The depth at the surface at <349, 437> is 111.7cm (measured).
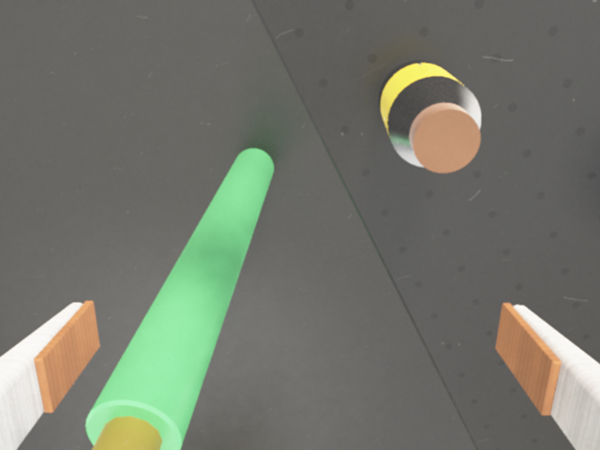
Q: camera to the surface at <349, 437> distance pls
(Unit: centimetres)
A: 111.7cm
